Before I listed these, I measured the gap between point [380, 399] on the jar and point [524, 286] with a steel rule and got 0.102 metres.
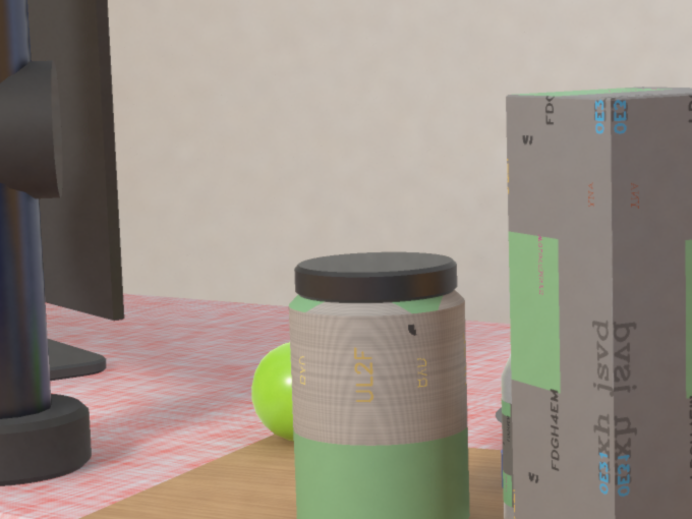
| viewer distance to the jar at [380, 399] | 0.649 metres. |
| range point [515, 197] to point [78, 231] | 0.372 metres. |
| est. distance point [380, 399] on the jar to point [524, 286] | 0.102 metres. |
